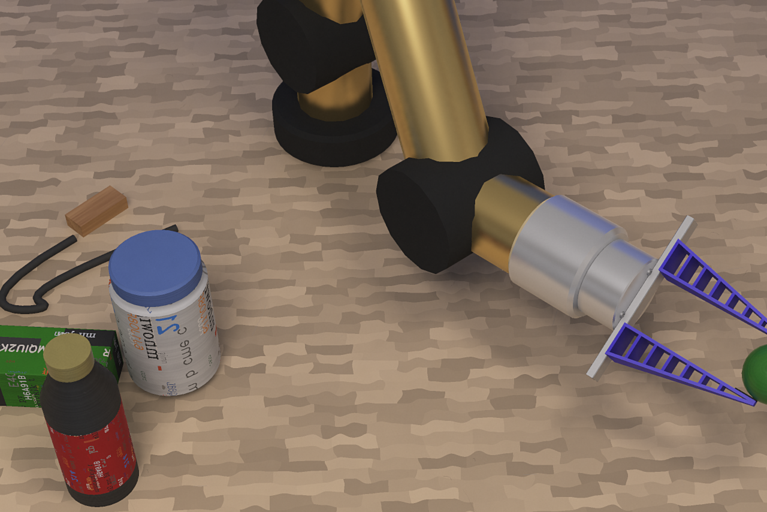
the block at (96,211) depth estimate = 1161mm
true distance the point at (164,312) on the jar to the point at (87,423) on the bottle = 101mm
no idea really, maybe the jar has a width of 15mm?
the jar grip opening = 68mm
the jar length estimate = 124mm
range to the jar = 970mm
